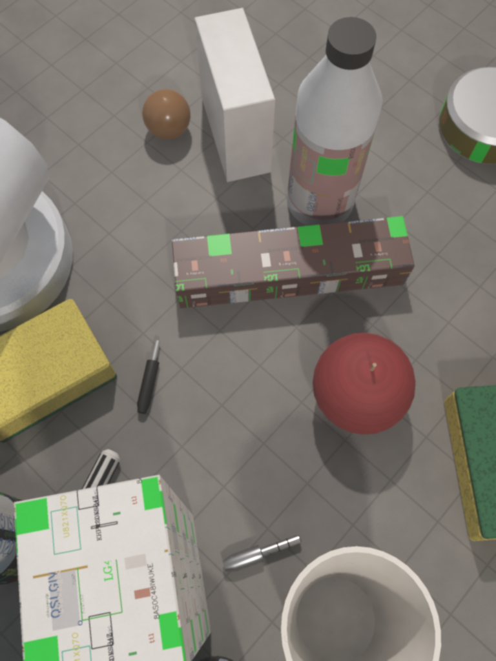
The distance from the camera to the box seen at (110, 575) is 27.6 cm.
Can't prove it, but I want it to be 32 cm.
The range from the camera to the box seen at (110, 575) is 27.6 cm.
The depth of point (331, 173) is 48.7 cm.
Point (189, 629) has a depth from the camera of 30.4 cm.
